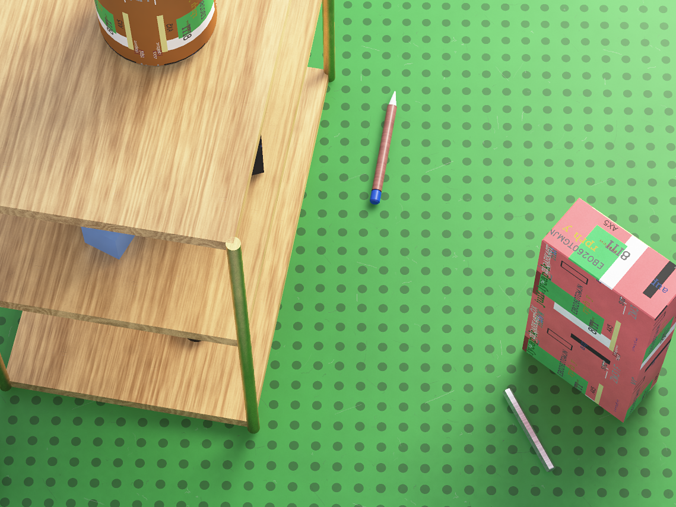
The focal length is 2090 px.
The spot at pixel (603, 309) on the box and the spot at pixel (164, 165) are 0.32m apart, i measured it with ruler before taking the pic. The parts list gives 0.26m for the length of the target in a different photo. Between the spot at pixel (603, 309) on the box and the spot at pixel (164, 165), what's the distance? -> It's 0.32m, as stated.
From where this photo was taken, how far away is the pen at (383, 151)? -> 1.6m from the camera.
